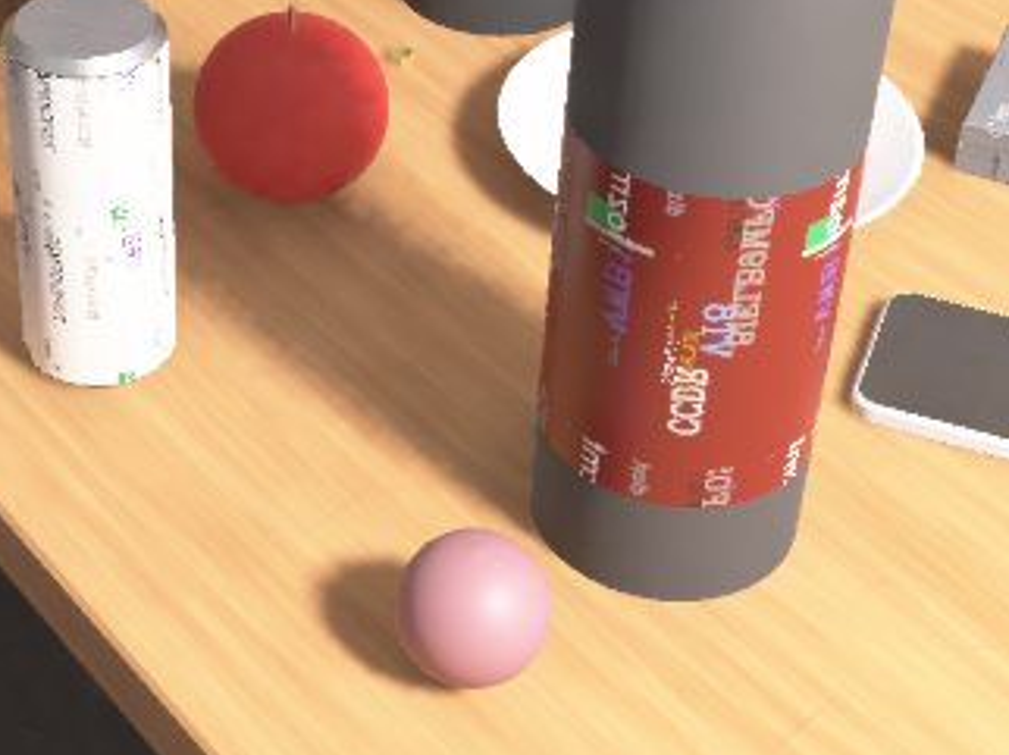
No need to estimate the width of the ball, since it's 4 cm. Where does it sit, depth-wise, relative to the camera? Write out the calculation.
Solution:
Physical size ≈ 4.0 cm (given)
Endpoints: (396, 609), (549, 609)
Apparent size = 549 - 396 = 153 px
Focal length ≈ 2330 px
Depth = focal length · physical size / apparent size = 2330 · 4.0 / 153 = 60.9 cm
